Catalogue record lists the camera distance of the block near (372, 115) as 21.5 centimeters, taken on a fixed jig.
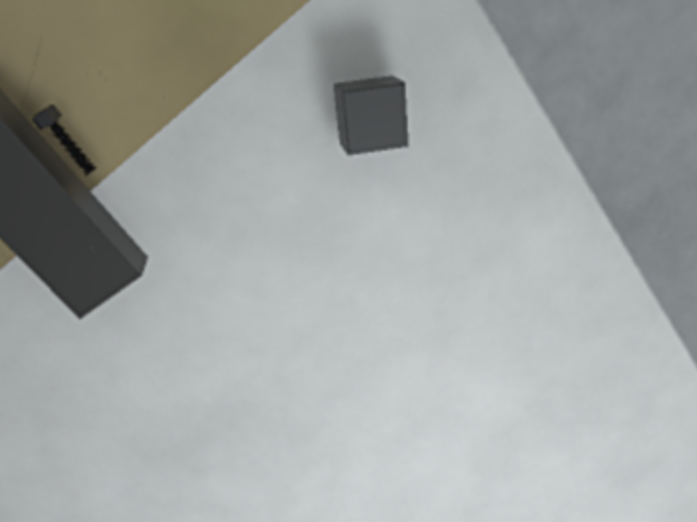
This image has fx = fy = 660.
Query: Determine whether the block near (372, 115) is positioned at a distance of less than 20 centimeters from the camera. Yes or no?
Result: no
